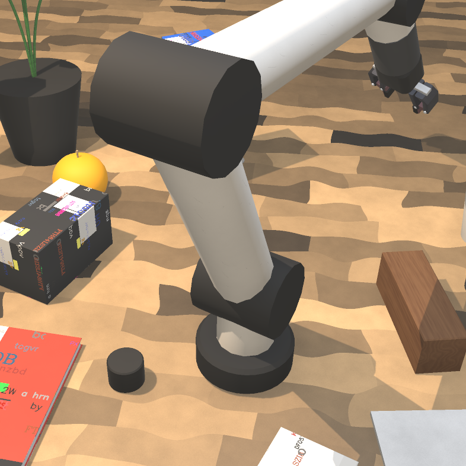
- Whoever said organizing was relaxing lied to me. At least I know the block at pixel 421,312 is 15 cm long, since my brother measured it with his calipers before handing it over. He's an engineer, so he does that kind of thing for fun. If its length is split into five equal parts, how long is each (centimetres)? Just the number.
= 3
